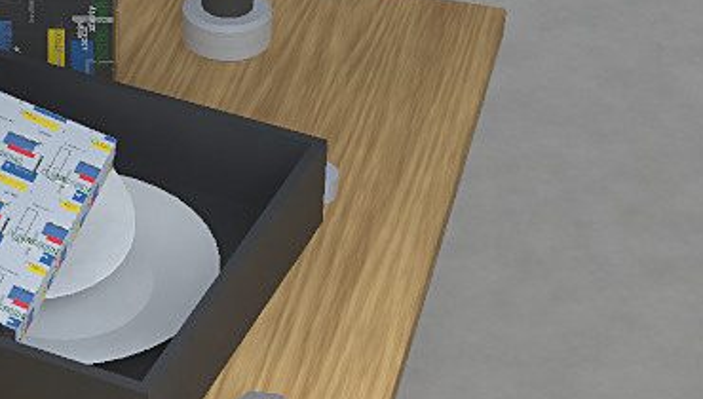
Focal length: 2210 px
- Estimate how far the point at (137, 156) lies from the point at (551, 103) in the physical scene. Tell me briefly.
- As the crow flies, the point at (551, 103) to the point at (137, 156) is 1.37 meters.
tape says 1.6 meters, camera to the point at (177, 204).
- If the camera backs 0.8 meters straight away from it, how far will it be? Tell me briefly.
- Going by the figure you gave, it's 2.4 meters.
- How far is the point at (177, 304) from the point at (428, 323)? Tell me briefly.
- The 3D distance between the point at (177, 304) and the point at (428, 323) comes to 1.08 meters.
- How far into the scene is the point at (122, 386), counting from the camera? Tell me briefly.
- The point at (122, 386) sits 1.37 meters from the camera.
